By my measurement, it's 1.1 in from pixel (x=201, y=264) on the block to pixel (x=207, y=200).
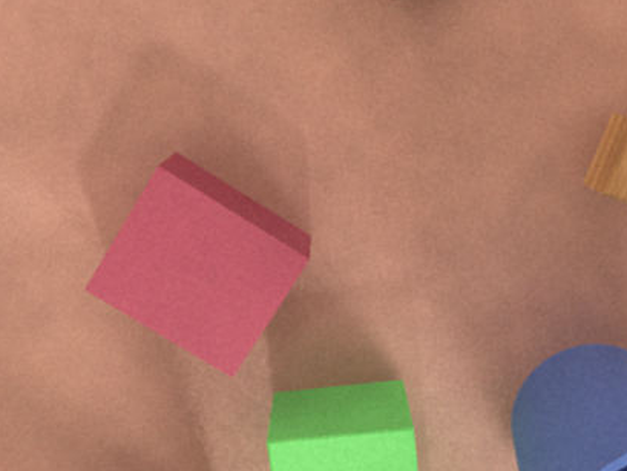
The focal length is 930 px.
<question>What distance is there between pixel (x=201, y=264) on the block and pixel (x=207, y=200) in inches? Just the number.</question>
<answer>1.1</answer>
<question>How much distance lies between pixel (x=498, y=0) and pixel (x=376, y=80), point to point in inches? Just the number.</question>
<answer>2.5</answer>
